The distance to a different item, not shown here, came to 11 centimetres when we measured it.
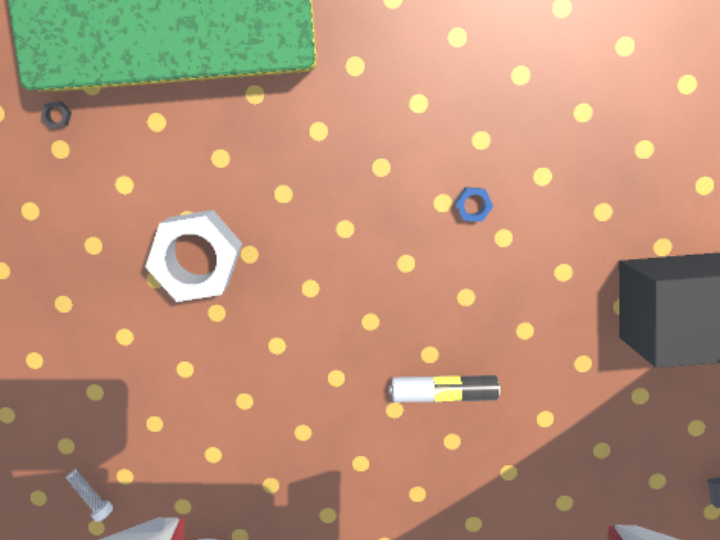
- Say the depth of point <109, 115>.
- 28 centimetres
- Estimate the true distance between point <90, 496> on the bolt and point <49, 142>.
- 15.5 centimetres
